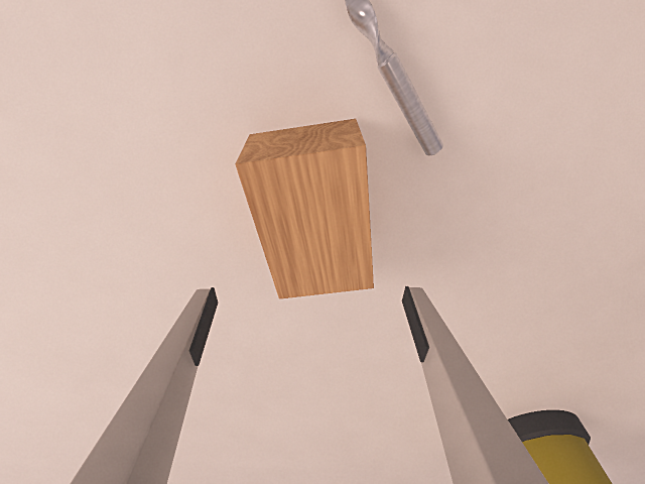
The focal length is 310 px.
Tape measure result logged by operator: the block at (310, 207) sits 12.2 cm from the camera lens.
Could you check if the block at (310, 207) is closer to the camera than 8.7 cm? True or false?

False

